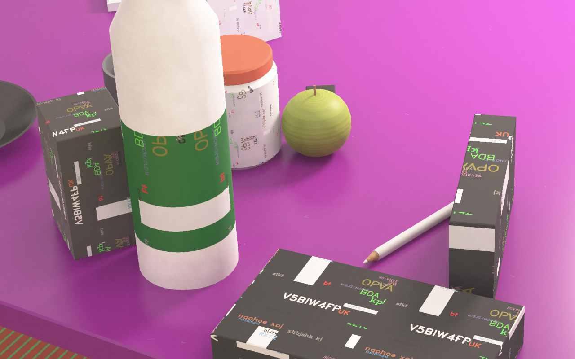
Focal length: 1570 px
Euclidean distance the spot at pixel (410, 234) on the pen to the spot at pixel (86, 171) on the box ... 0.29 m
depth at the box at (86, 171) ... 1.35 m
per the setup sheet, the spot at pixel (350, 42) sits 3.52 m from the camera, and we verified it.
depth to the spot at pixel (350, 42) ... 3.52 m
